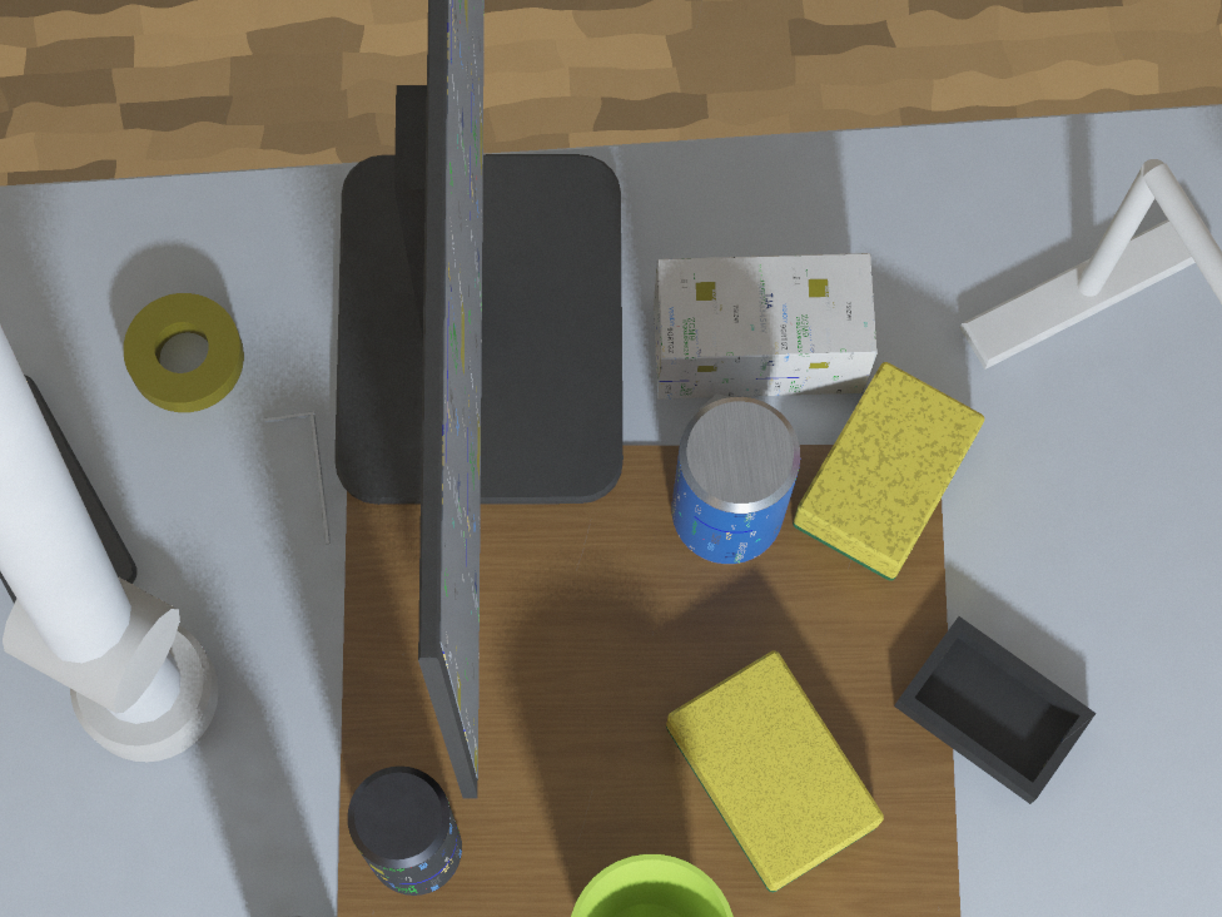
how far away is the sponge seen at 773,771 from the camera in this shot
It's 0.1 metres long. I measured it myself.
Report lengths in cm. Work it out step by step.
Physical size ≈ 10.0 cm (from the question)
Endpoints: (719, 683), (828, 857)
Apparent size = sqrt((828 - 719)^2 + (857 - 683)^2) = 205 px
Focal length ≈ 2410 px
Distance = focal length * physical size / apparent size = 2410 * 10.0 / 205 = 117.6 cm
